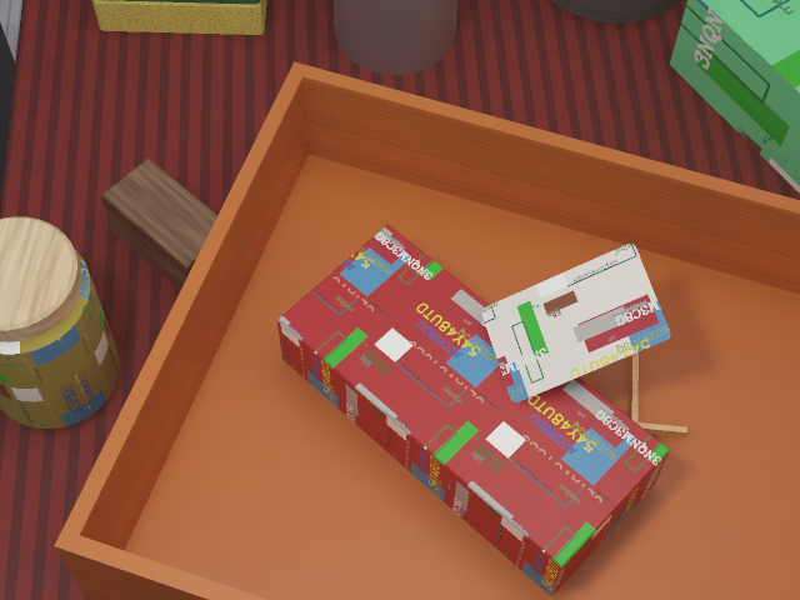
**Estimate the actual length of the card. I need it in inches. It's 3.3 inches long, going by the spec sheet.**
3.3 inches.

